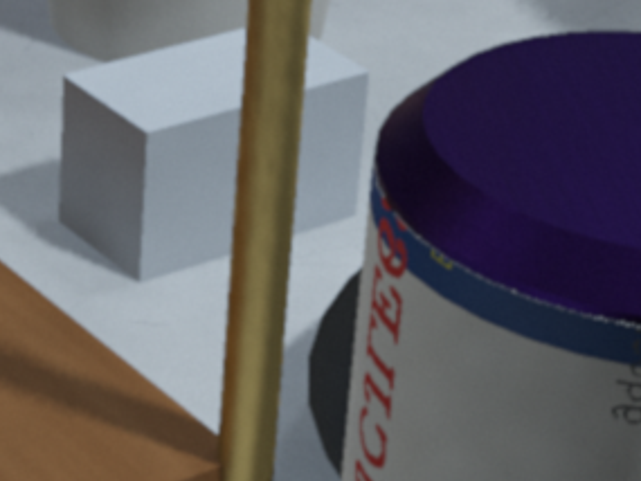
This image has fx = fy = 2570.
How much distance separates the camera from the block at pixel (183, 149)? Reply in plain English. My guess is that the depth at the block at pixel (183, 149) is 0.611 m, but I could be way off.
In camera coordinates, the block at pixel (183, 149) has a depth of 0.461 m.
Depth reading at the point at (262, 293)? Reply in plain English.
The scene depth at the point at (262, 293) is 0.384 m.
